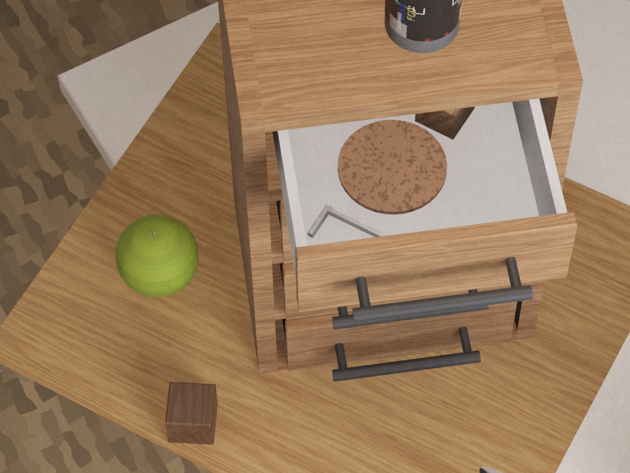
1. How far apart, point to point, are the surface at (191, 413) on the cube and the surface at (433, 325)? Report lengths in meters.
0.23 m.
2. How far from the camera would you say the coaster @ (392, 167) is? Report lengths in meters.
1.55 m.
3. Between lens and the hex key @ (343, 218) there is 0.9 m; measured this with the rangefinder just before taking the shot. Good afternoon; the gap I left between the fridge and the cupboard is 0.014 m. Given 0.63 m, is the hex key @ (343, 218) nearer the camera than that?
Nope.
